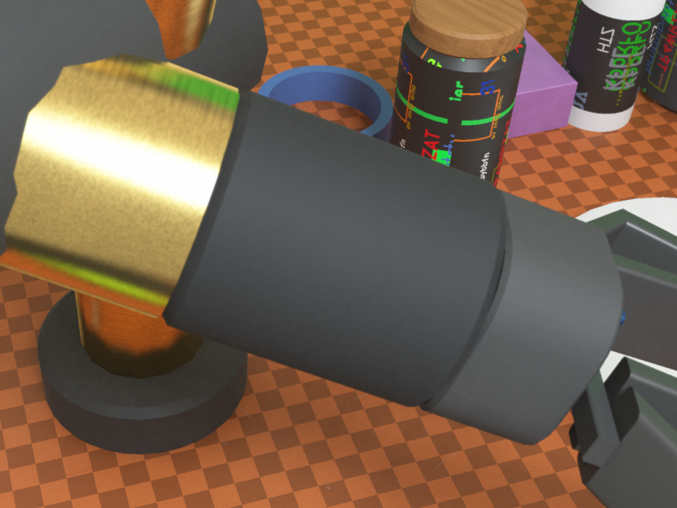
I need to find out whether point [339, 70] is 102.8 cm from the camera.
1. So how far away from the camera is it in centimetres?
Around 77.3 cm
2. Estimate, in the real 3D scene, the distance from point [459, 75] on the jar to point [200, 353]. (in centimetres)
Around 20 cm
